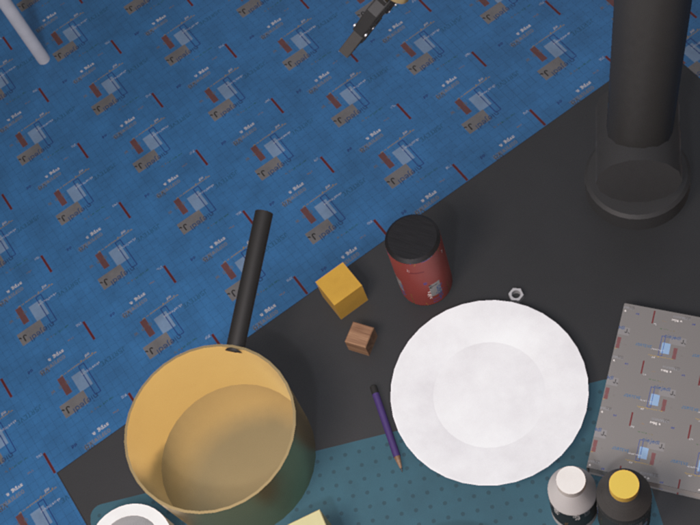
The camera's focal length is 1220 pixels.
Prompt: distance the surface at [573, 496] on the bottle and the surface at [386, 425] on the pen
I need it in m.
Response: roughly 0.26 m

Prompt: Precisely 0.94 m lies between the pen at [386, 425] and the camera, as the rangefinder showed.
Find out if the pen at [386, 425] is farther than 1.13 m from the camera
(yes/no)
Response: No.

